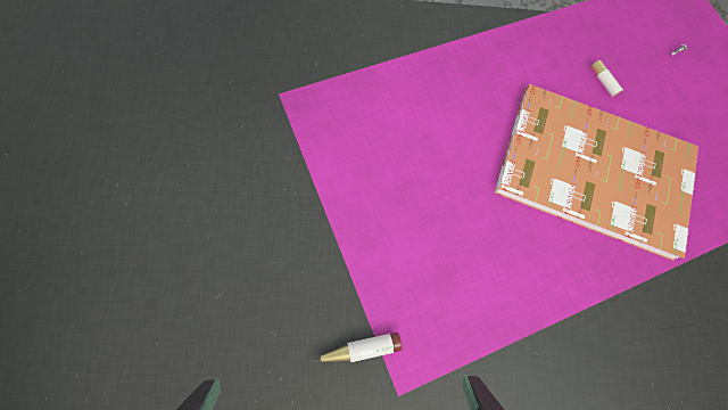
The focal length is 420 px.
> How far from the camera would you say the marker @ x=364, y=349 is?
roughly 416 mm
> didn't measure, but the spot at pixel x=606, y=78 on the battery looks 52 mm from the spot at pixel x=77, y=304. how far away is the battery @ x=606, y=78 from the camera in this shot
roughly 546 mm
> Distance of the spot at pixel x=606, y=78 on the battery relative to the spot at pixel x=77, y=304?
roughly 673 mm
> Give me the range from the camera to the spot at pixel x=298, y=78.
roughly 525 mm
